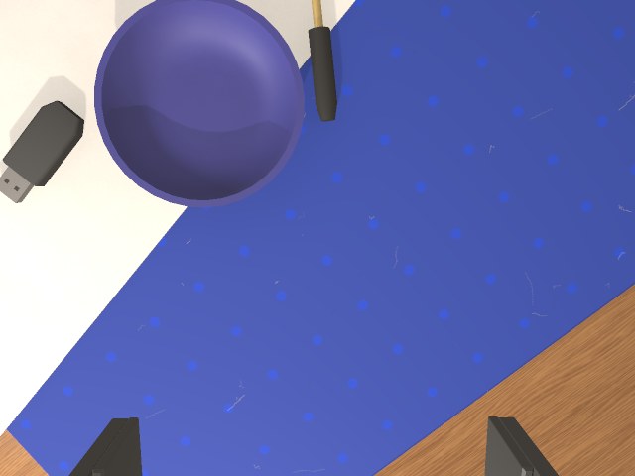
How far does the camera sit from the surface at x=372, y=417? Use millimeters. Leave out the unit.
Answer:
237
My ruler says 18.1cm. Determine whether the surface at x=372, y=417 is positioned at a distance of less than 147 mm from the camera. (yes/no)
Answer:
no
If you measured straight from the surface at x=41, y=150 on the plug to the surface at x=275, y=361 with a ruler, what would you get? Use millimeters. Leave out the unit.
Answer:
107
